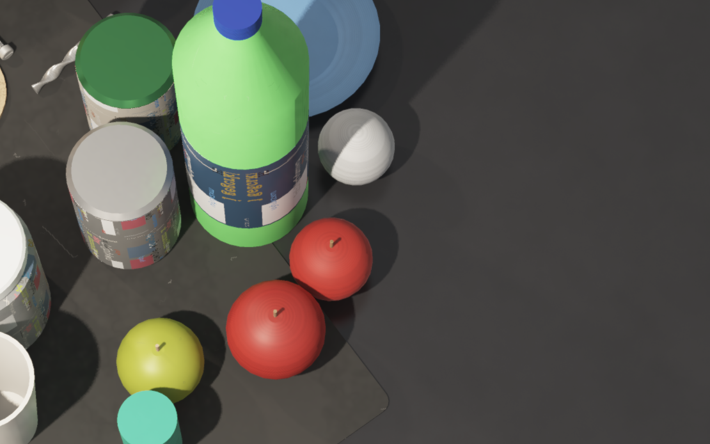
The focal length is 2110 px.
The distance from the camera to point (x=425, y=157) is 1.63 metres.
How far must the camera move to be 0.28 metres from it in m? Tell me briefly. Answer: Going by the figure you gave, it's 1.35 metres.
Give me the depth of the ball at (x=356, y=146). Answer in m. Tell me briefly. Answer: 1.57 metres from the camera.
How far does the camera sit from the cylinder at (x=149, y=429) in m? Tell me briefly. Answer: 1.48 metres from the camera.
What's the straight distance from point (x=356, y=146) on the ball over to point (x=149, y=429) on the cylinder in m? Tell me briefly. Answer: 0.27 metres
